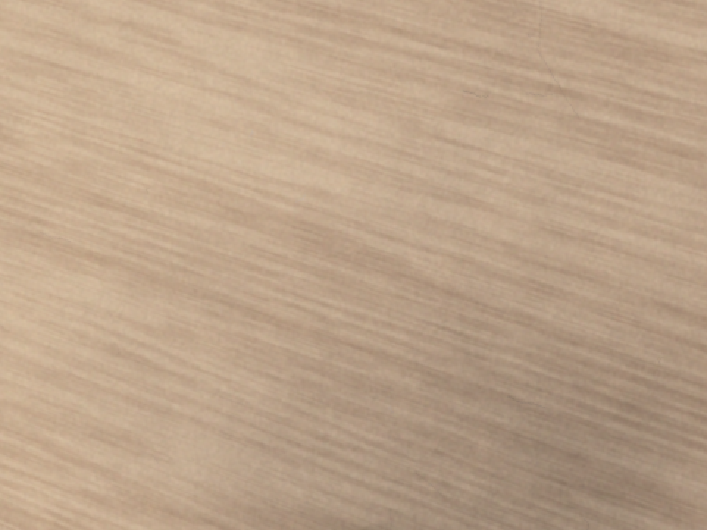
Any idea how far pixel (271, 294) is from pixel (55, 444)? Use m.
0.106 meters.
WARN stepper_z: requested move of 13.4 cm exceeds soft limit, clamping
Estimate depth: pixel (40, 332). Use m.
0.316 meters.
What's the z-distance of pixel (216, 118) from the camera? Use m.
0.275 meters.
